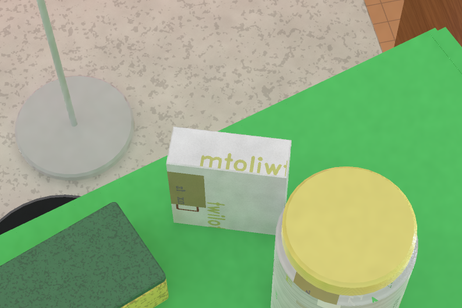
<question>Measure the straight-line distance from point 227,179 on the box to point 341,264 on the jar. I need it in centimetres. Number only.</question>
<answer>11.8</answer>
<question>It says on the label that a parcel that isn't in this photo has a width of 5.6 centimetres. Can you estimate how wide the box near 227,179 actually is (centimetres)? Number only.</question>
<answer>7.5</answer>
